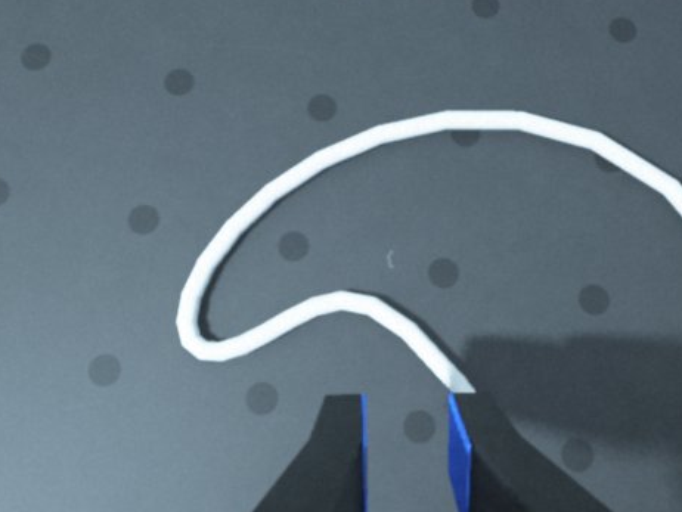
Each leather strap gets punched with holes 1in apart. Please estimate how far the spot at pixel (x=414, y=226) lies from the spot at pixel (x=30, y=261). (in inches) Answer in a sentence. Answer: The spot at pixel (x=414, y=226) and the spot at pixel (x=30, y=261) are 4.9in apart.
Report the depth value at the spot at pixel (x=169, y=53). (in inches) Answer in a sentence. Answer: The distance from the camera to the spot at pixel (x=169, y=53) is 9in.
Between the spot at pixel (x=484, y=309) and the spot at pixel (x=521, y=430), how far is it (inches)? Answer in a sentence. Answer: The segment joining the spot at pixel (x=521, y=430) and the spot at pixel (x=484, y=309) has a length of 1.6in.
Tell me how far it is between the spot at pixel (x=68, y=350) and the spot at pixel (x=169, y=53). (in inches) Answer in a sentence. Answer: The straight-line distance between the spot at pixel (x=68, y=350) and the spot at pixel (x=169, y=53) is 4.2in.
